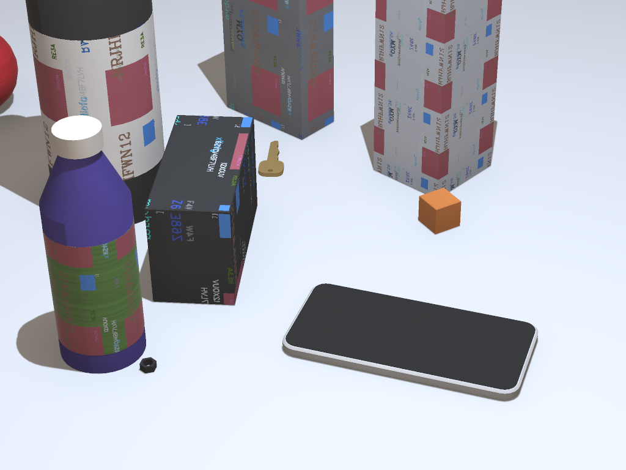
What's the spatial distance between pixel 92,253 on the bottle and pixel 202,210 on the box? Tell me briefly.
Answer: Just about 0.097m.
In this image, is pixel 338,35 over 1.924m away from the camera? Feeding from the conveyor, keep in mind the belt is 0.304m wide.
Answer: nope
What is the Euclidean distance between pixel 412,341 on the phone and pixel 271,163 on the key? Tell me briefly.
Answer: Roughly 0.255m.
